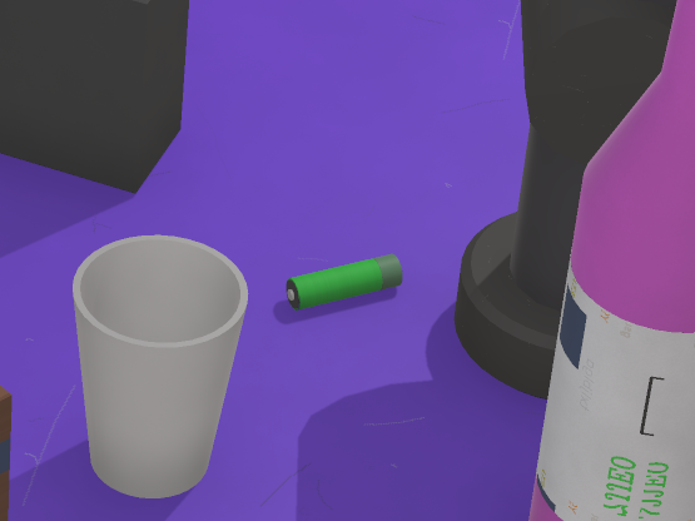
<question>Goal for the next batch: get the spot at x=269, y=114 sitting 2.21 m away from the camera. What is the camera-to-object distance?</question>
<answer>1.7 m.</answer>
